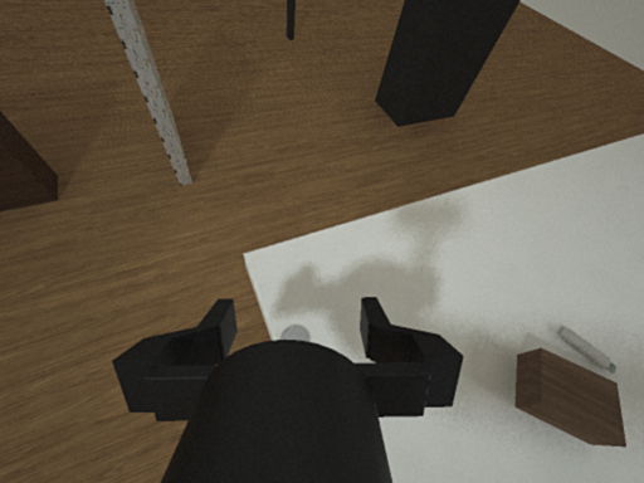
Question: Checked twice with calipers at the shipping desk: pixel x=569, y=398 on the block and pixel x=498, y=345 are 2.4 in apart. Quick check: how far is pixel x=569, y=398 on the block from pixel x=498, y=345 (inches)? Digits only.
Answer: 2.4

